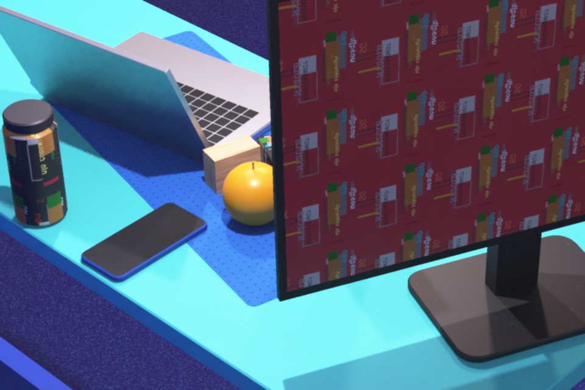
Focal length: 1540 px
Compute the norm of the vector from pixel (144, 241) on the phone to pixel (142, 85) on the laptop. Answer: about 0.2 metres
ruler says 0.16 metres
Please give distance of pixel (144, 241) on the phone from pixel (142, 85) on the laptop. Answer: 0.16 metres
